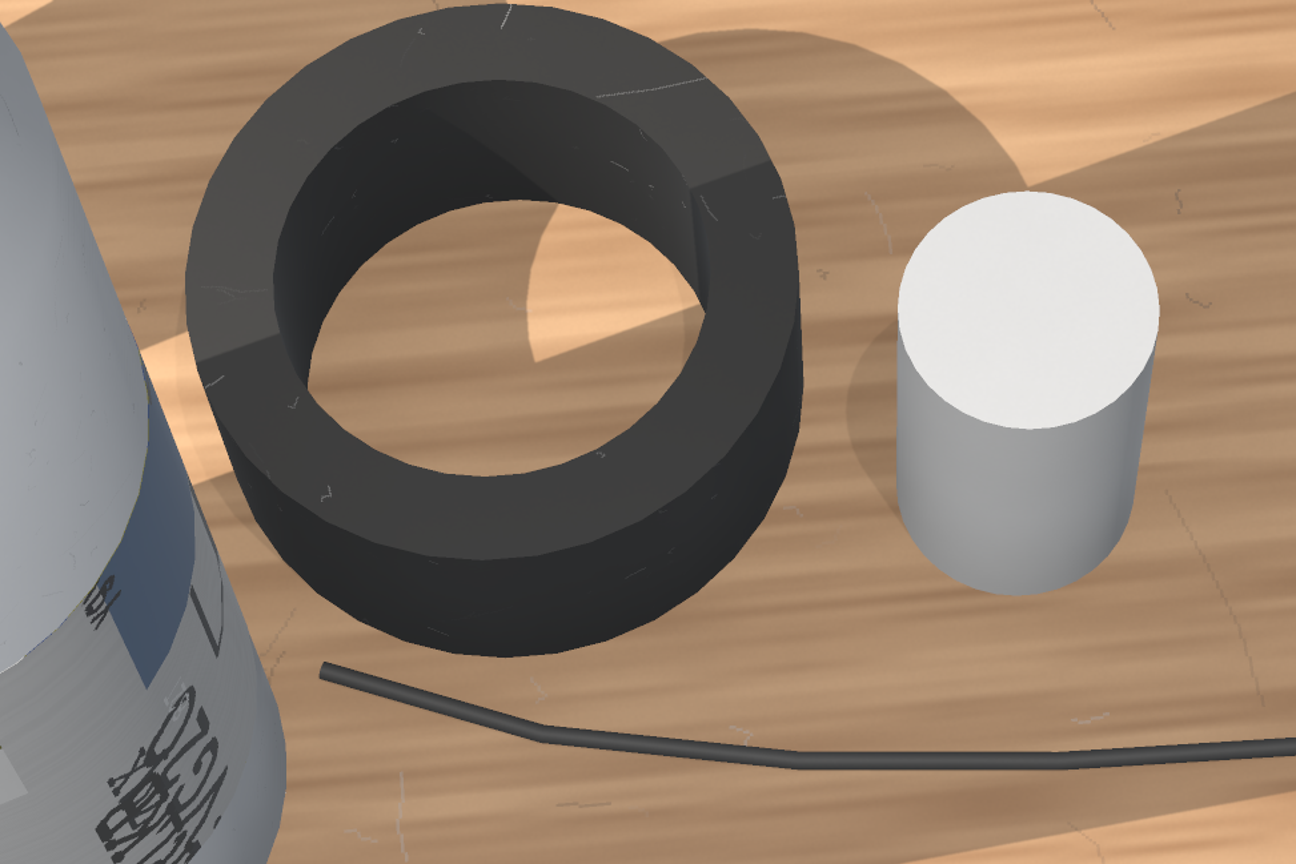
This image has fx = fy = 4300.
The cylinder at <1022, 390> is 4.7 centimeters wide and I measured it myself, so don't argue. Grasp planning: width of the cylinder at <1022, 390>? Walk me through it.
Actual span = 4.7 cm (from the question)
So the width is 4.7 cm.
